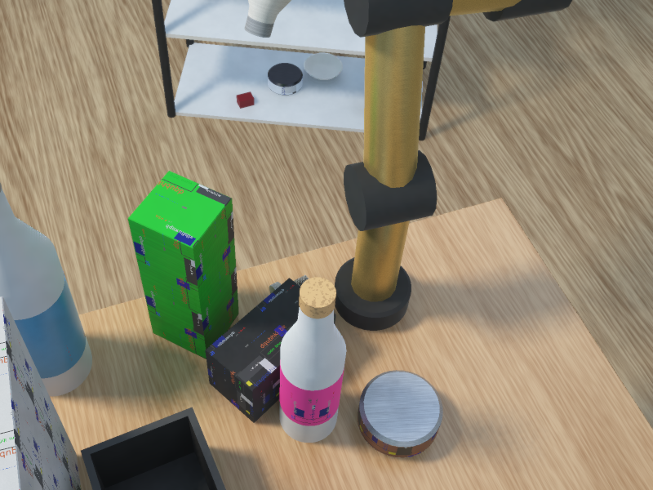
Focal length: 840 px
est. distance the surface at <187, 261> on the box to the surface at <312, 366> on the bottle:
150 mm
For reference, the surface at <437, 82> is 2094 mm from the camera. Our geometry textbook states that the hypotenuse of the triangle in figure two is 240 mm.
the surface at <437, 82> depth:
2094 mm
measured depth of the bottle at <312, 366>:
733 mm
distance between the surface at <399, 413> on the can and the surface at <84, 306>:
980 mm
